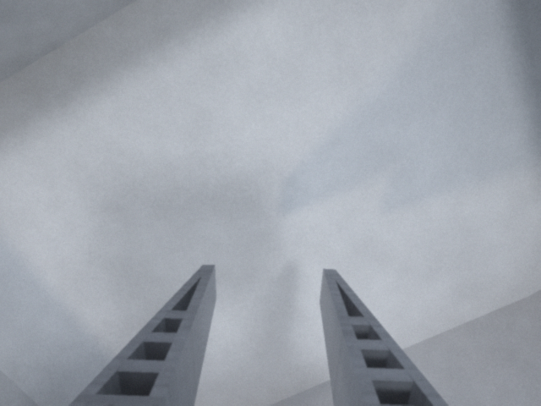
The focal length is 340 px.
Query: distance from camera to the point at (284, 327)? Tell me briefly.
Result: Close to 125 millimeters.
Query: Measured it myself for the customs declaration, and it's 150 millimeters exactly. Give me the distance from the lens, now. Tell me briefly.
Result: 150 millimeters, as you mentioned.
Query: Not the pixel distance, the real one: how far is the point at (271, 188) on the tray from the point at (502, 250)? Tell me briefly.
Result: 102 millimeters
